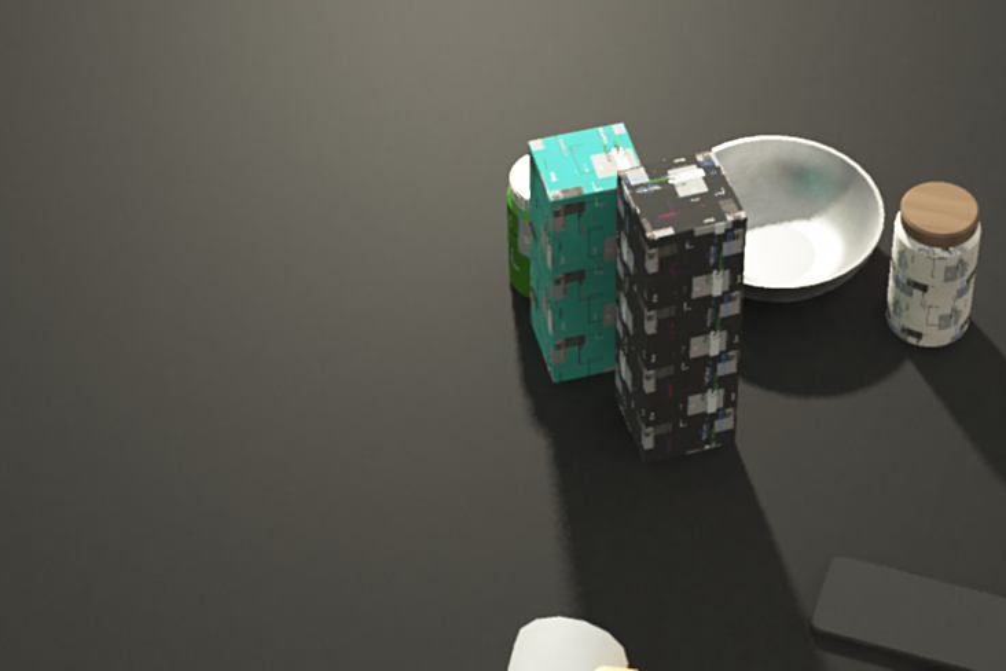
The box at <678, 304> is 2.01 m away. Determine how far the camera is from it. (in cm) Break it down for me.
Depth ~ 201.0 cm (as stated)
No estimate is needed, so the answer is 201.0 cm.
